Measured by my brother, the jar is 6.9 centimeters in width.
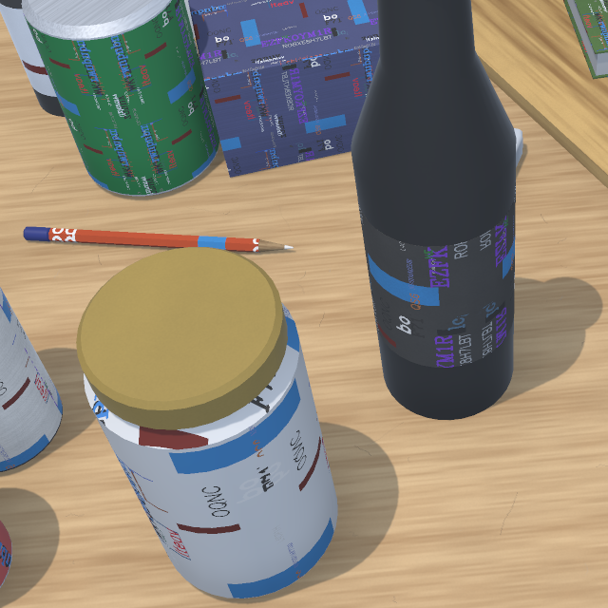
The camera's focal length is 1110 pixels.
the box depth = 55.1 centimeters
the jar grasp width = 6.9 centimeters
